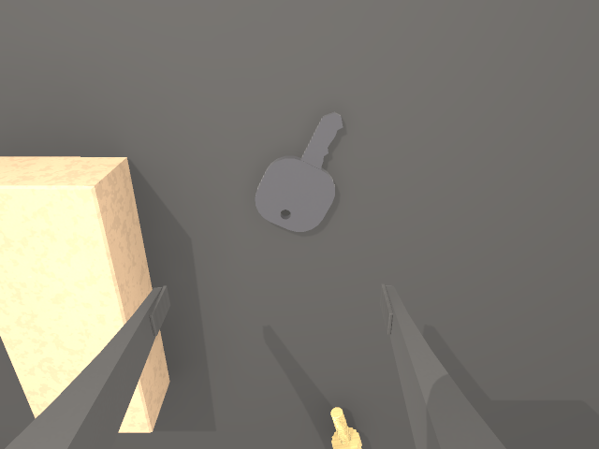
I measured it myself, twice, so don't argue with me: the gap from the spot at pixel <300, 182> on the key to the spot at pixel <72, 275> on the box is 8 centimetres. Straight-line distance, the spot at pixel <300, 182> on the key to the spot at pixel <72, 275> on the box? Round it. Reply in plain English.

No need to estimate: it's 8 centimetres.

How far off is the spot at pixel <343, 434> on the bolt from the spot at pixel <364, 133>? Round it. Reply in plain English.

Straight line: 14 centimetres.

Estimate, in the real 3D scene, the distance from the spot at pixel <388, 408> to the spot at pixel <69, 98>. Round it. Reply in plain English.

I get 19 centimetres.

